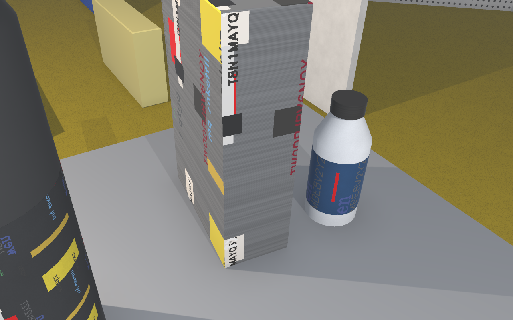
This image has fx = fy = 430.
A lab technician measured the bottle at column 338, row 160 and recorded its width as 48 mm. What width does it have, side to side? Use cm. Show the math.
Actual size = 4.8 cm (given)
Answer: 4.8 cm
